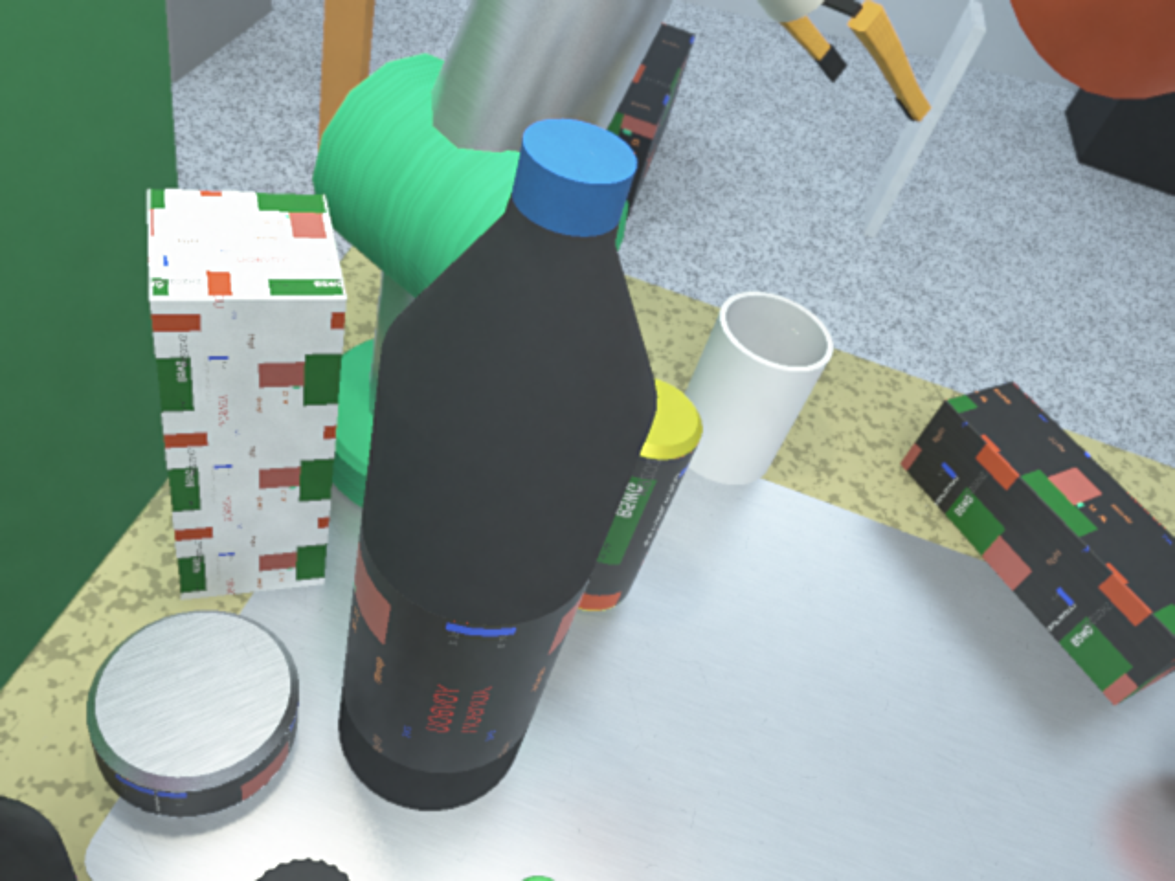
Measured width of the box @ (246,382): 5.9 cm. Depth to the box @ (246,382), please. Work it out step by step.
True span = 5.9 cm (from the question)
Edges: (160, 395), (337, 383)
Span in the image = √((337 - 160)² + (395 - 383)²) = 177 px
Focal length ≈ 970 px
Distance = focal length × true span / span in the image = 970 × 5.9 / 177 = 32.3 cm
